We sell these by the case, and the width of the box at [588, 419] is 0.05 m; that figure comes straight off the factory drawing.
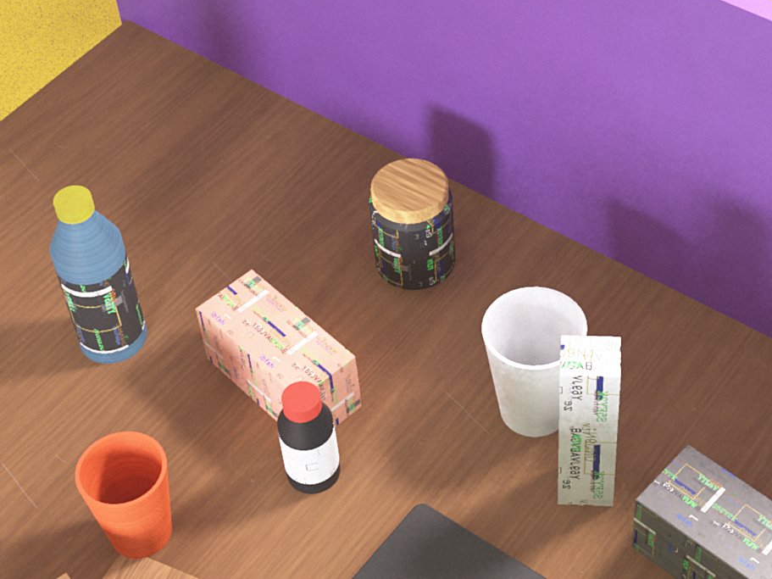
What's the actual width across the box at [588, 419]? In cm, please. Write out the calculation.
Actual span = 5.0 cm (given)
No estimate is needed, so the answer is 5.0 cm.
